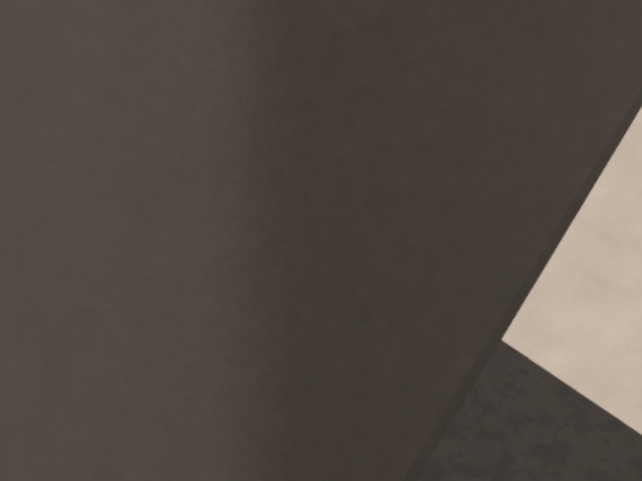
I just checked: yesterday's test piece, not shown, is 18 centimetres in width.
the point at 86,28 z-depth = 40.1 centimetres
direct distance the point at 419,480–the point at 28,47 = 51.7 centimetres
